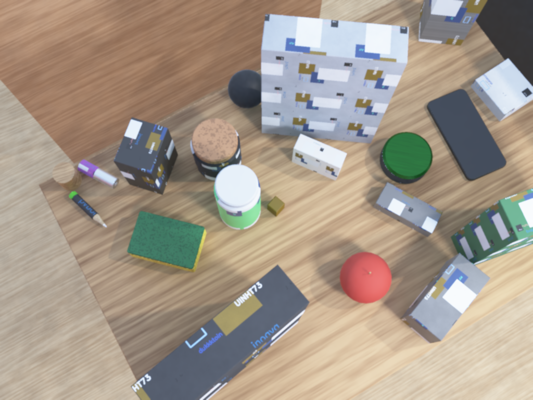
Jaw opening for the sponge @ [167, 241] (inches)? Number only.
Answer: 2.9
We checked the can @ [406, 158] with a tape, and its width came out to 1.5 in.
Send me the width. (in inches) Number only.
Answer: 1.5
